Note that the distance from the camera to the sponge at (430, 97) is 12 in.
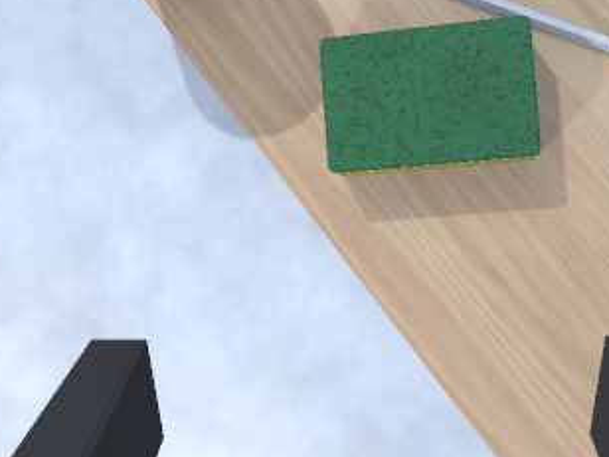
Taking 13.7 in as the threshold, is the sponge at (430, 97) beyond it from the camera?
No
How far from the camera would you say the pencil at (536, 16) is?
It's 12.4 in away.
